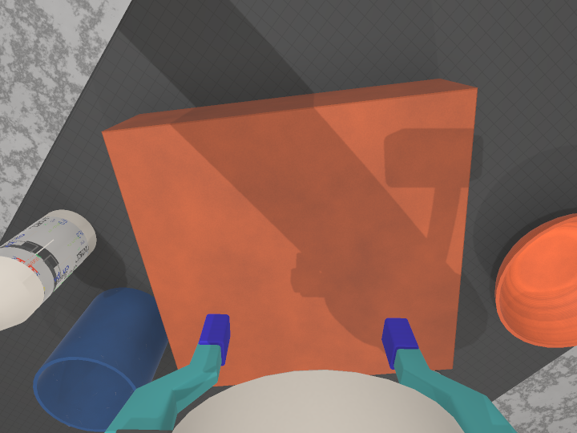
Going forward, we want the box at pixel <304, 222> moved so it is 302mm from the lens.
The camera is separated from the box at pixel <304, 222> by 263mm.
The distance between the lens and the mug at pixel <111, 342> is 306mm.
